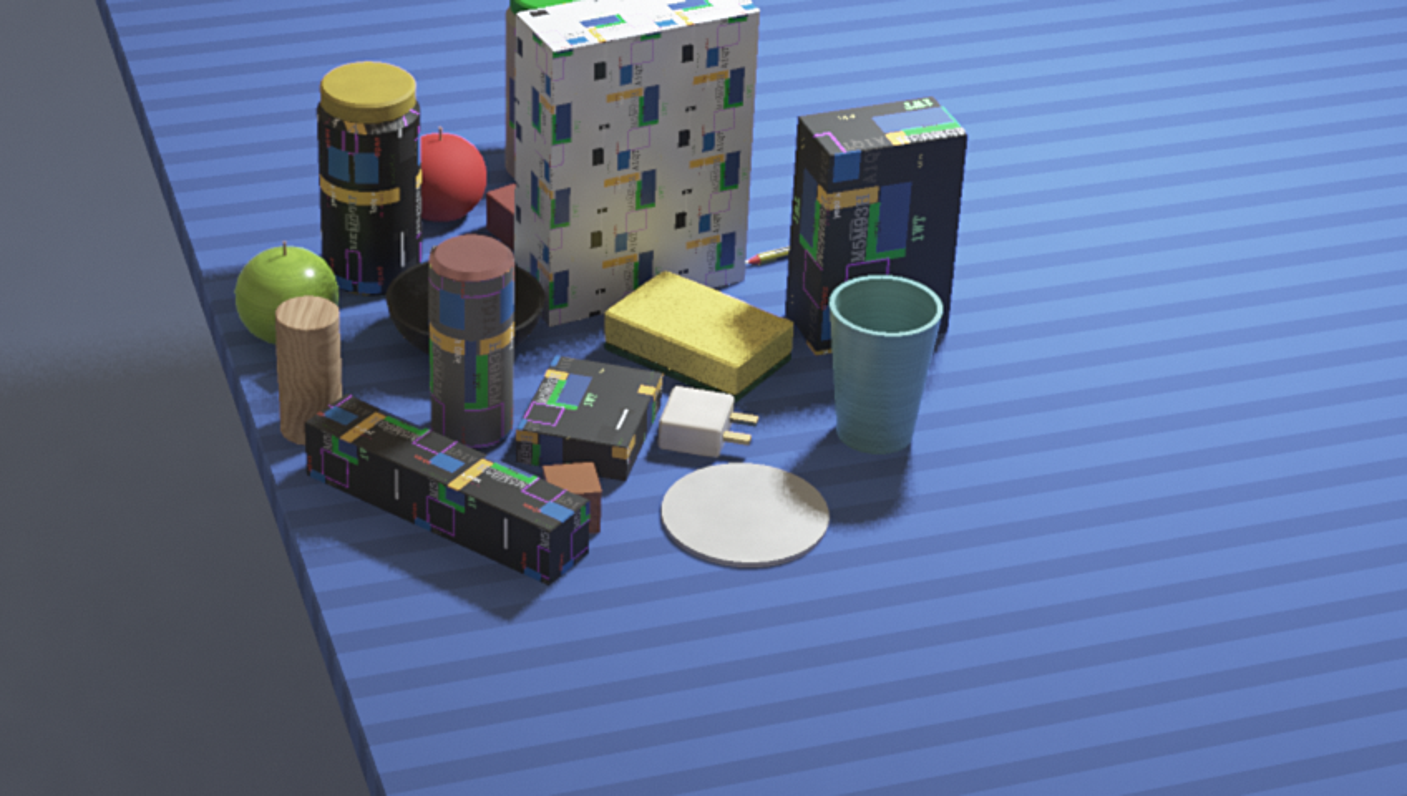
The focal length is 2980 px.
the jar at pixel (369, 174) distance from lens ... 6.6 ft.
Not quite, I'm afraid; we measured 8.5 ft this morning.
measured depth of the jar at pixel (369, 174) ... 8.5 ft.
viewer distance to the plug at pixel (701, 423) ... 8.1 ft.
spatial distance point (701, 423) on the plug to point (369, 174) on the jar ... 1.2 ft.
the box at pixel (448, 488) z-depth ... 7.7 ft.
